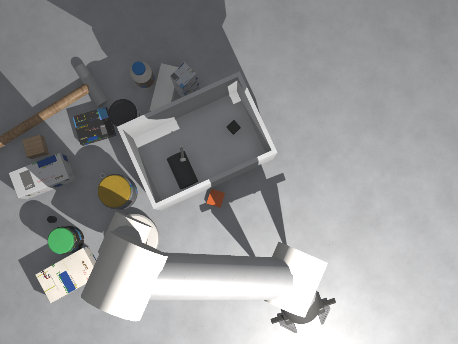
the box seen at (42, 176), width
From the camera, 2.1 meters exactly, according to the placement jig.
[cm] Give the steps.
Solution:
Depth ≈ 210.0 cm (given)
Endpoints: (36, 162), (48, 191)
Apparent size = √((48 - 36)² + (191 - 162)²) = 31 px
Focal length ≈ 690 px
Physical size = depth · apparent size / focal length = 210.0 · 31 / 690 = 9.4 cm
